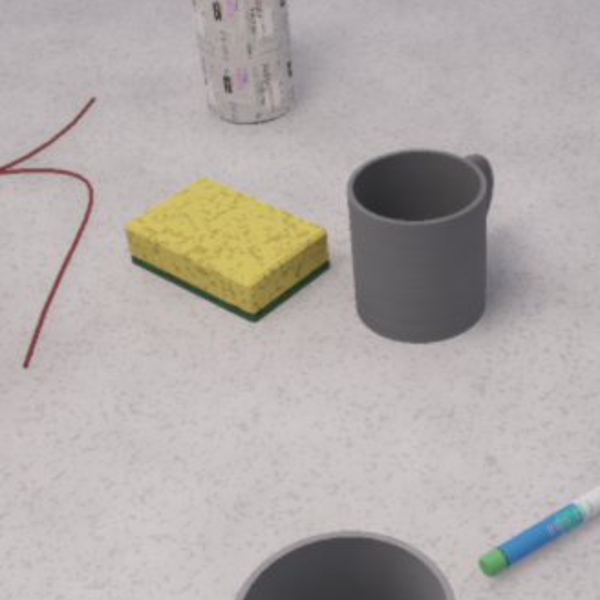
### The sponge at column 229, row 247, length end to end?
about 4.3 inches

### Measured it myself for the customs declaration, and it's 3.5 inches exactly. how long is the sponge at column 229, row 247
3.5 inches

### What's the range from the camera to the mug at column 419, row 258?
about 20.6 inches

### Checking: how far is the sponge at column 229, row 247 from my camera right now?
about 22.7 inches

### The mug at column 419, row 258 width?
about 2.3 inches

